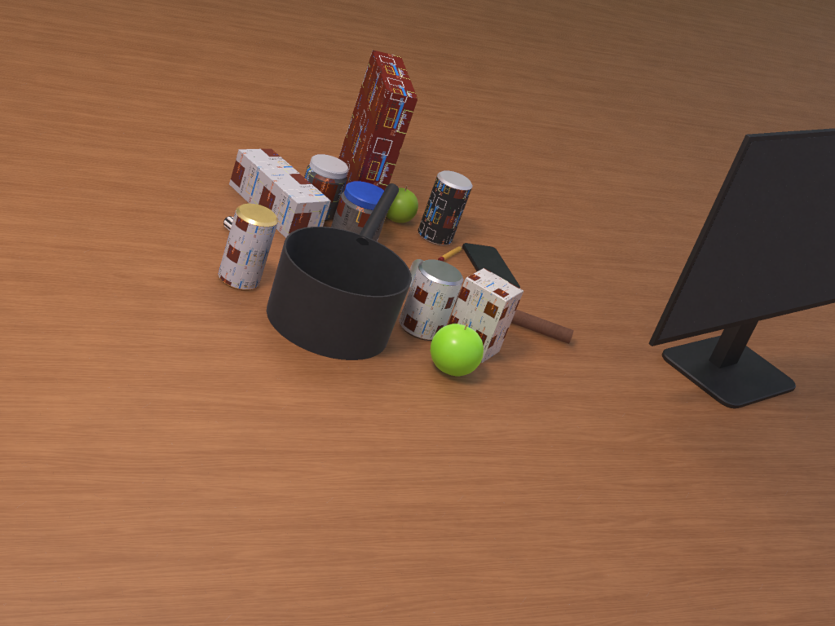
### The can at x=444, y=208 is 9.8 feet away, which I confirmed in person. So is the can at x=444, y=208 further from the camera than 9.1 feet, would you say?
Yes

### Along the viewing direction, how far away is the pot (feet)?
Around 8.8 feet

